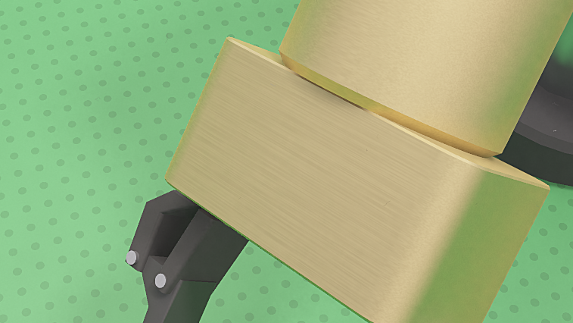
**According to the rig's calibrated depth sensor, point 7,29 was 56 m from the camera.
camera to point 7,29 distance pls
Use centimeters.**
Roughly 56.4 cm. The 56 m figure must have the wrong number or unit.

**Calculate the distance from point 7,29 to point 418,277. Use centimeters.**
38.3 cm

